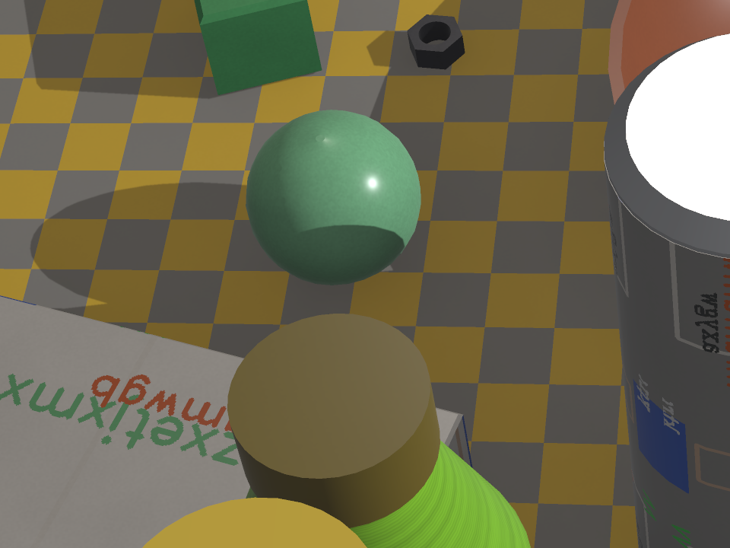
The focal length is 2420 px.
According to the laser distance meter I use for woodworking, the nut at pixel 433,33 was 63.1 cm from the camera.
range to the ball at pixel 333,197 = 55.4 cm.
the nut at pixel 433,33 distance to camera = 63.1 cm.
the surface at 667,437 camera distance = 45.9 cm.
